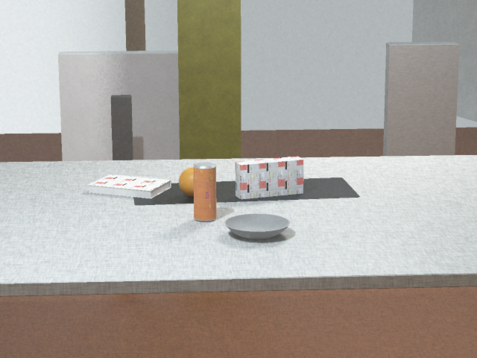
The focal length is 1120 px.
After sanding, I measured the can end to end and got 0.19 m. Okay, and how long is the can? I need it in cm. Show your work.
Actual size = 19.0 cm (your figure)
There's nothing to calculate: the length is 19.0 cm.
